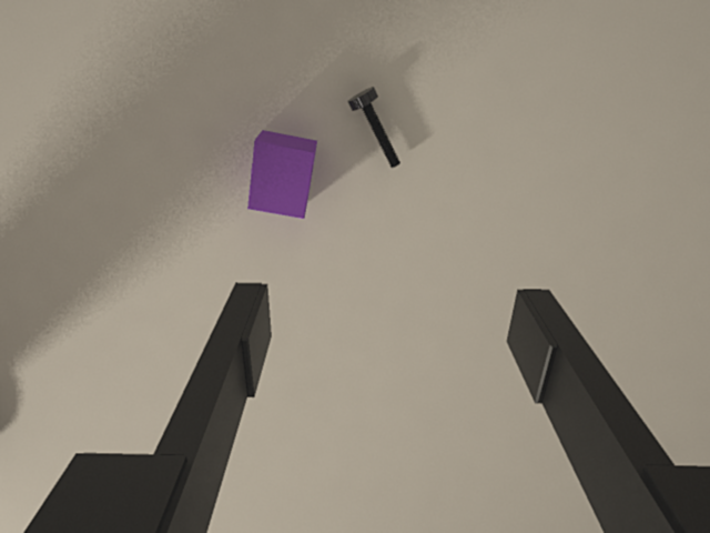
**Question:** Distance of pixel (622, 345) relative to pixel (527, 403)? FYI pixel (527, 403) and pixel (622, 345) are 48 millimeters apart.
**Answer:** 48 millimeters

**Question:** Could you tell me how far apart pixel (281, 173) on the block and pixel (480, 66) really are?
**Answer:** roughly 72 millimeters

